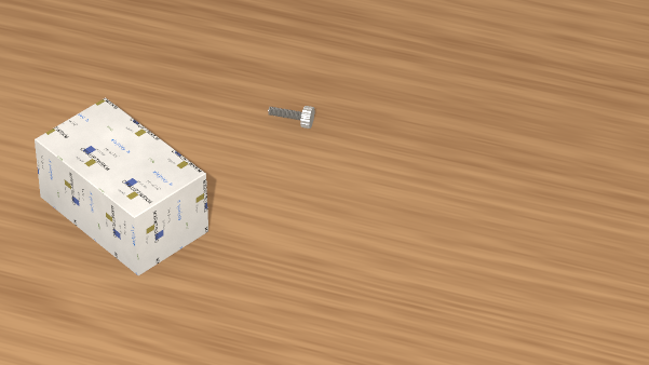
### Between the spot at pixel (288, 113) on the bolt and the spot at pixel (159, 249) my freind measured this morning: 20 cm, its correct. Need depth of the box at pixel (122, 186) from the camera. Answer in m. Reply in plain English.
2.02 meters.

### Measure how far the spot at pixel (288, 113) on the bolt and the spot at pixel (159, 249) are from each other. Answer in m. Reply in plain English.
You said it's 0.2 meters.

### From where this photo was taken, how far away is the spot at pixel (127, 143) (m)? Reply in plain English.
It's 2.06 meters away.

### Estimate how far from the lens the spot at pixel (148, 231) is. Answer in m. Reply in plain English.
The depth is 2.02 meters.

